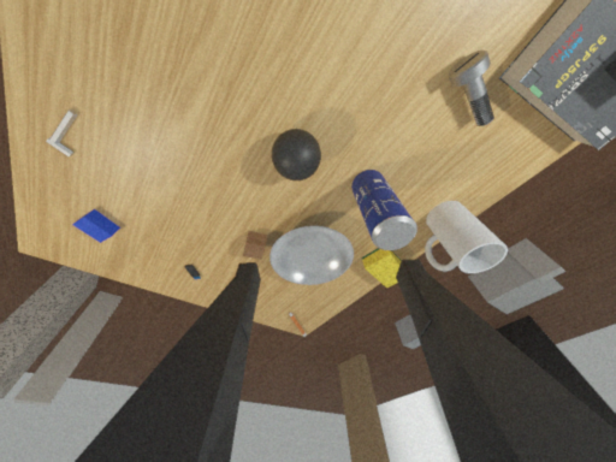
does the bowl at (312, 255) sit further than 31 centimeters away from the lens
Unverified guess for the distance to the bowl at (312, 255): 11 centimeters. Yes
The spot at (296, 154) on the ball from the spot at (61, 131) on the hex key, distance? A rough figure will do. 31 centimeters
